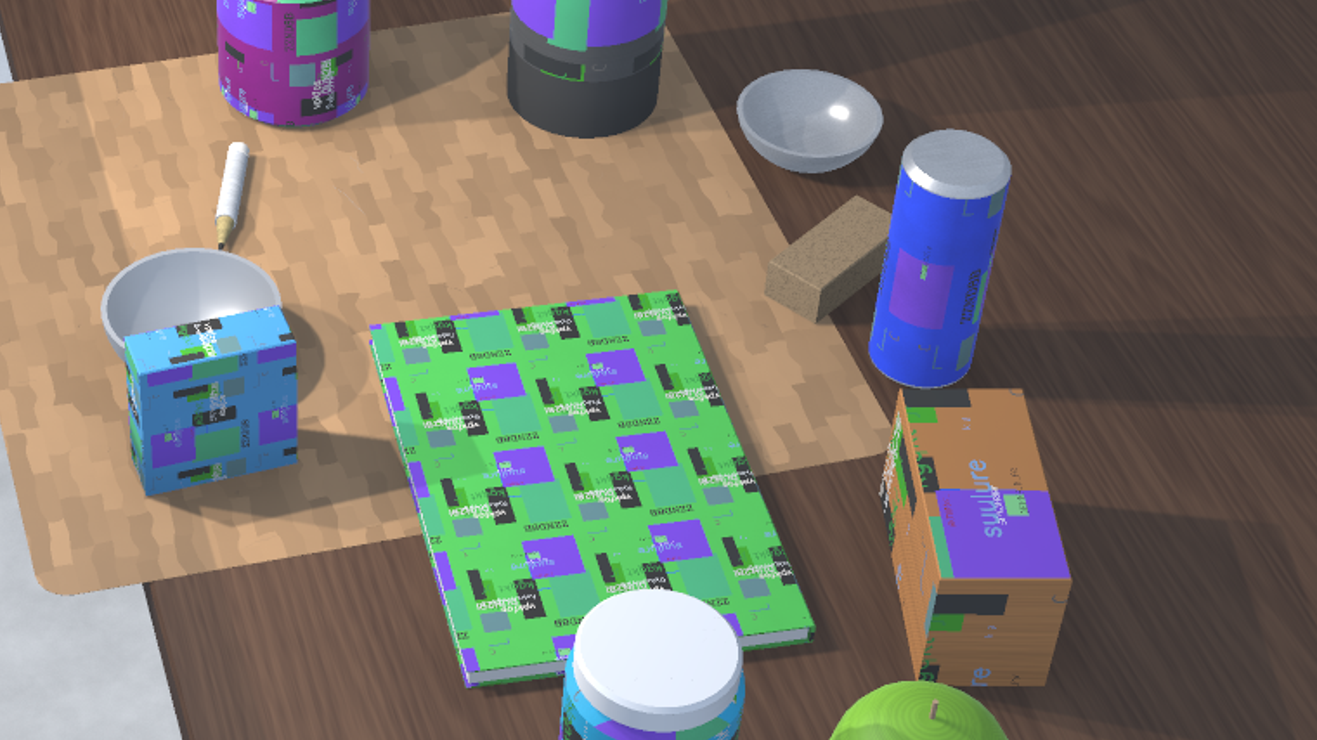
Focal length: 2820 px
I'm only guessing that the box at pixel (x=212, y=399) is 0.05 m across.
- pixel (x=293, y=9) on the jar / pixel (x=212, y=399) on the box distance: 0.29 m
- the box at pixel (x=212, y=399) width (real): 0.08 m
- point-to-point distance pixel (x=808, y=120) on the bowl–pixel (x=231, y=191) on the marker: 0.34 m
